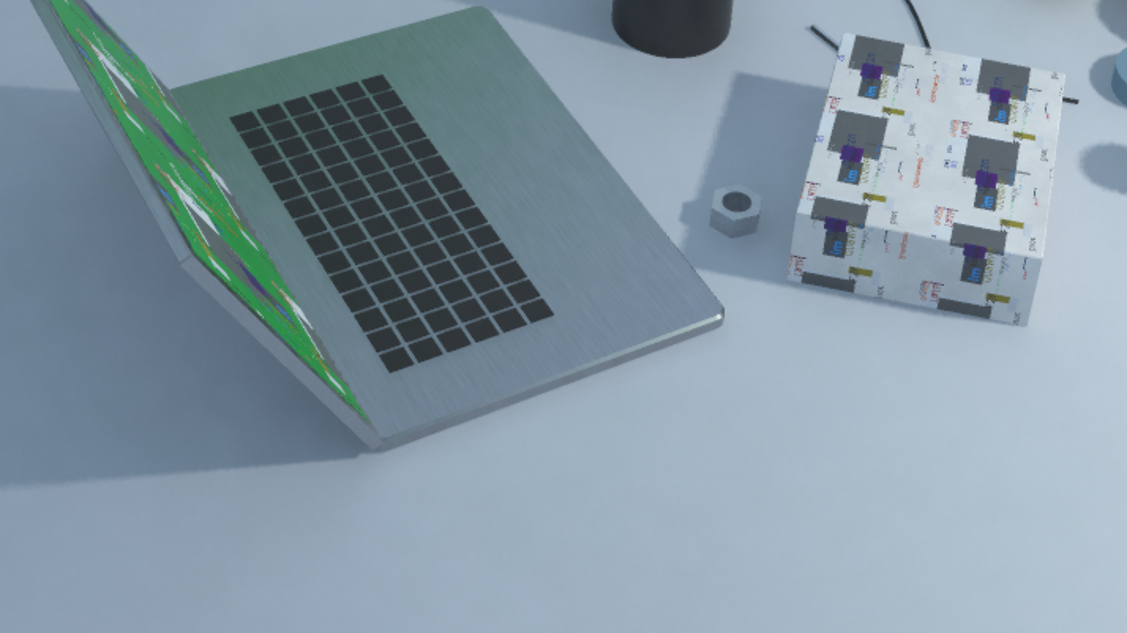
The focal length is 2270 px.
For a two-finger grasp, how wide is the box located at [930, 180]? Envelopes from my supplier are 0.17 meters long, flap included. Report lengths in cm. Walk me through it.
Depth ≈ 150.6 cm
Endpoints: (812, 155), (1049, 201)
Size in the image = √((1049 - 812)² + (201 - 155)²) = 241 px
Real size = depth × size in the image / focal length = 150.6 × 241 / 2270 = 16.0 cm
